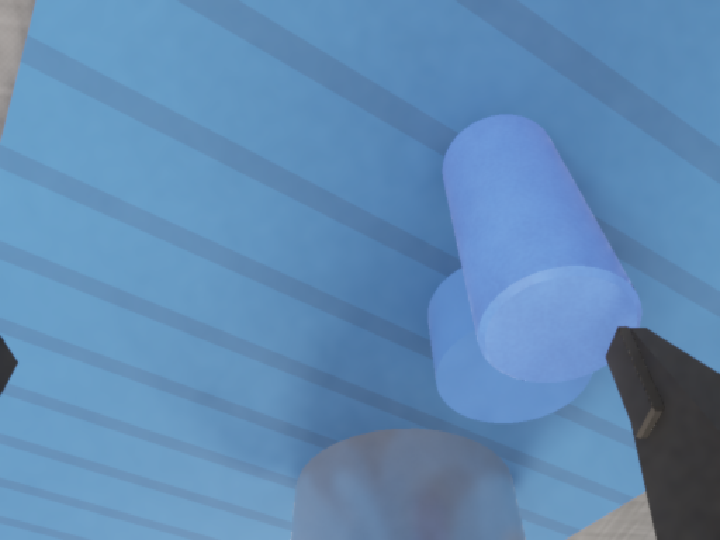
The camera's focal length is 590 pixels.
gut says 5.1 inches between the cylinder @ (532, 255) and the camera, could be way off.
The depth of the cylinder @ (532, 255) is 3.9 inches.
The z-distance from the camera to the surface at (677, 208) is 6.2 inches.
